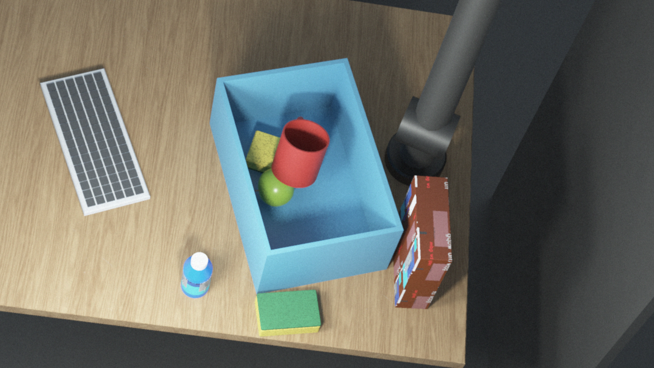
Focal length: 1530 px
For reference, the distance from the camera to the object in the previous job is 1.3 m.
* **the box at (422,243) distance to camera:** 2.7 m
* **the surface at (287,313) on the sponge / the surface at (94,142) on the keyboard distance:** 0.5 m
